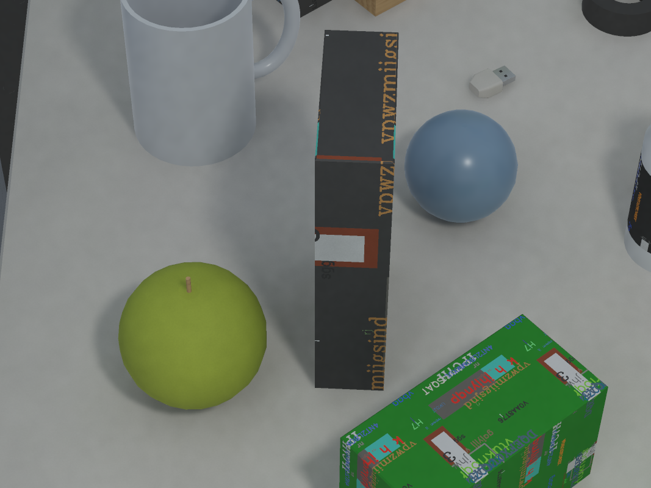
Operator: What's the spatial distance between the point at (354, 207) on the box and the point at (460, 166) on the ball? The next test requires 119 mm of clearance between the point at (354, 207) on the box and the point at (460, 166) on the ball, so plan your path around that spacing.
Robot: 161 mm
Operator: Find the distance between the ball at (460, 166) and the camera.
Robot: 976 mm
